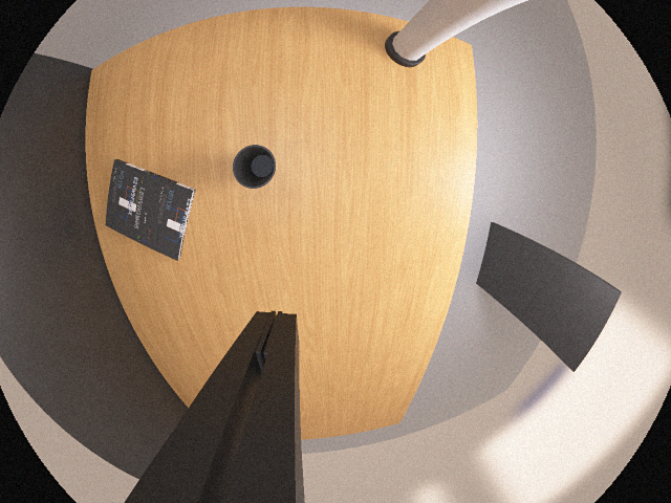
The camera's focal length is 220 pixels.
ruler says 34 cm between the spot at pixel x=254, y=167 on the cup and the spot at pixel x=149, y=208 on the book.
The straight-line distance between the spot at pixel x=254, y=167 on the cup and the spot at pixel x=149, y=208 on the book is 34 cm.
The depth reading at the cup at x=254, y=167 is 51.2 cm.
